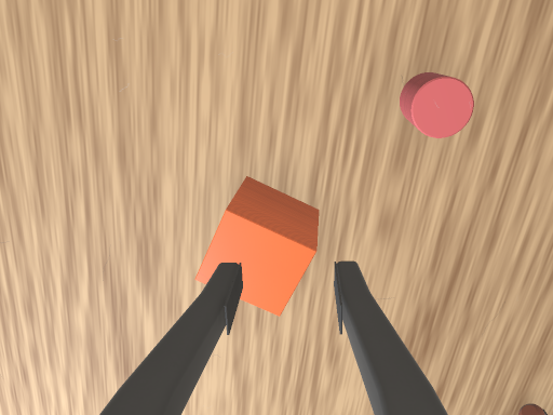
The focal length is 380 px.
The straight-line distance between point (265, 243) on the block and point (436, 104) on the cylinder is 0.093 m.
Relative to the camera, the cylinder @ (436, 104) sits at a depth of 0.151 m.
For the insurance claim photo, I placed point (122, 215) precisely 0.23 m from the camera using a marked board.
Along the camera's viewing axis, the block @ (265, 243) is 0.172 m out.
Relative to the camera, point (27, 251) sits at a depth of 0.248 m.
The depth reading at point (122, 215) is 0.23 m.
